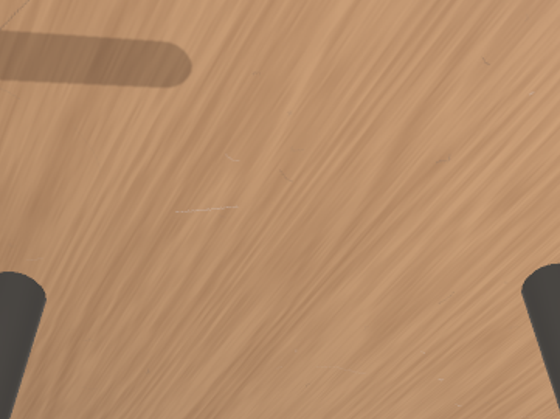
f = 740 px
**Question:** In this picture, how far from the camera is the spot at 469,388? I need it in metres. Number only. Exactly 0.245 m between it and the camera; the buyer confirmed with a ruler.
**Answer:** 0.245

